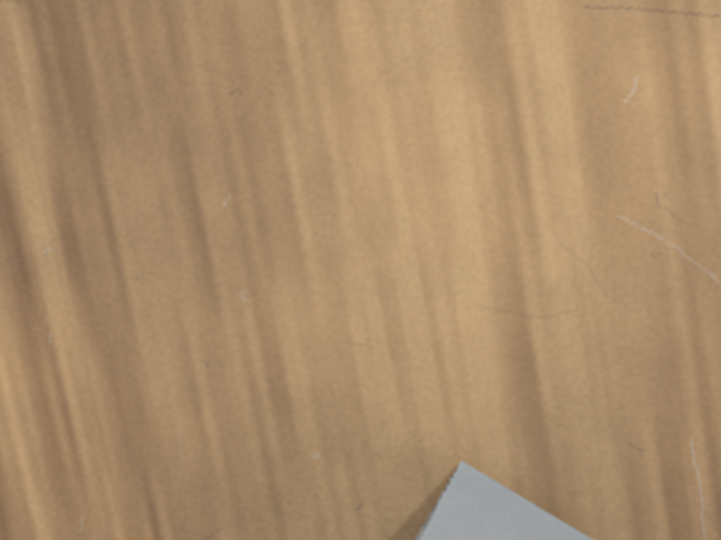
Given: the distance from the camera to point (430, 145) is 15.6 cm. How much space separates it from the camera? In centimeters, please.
15.6 cm
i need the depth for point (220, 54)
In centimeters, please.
16.6 cm
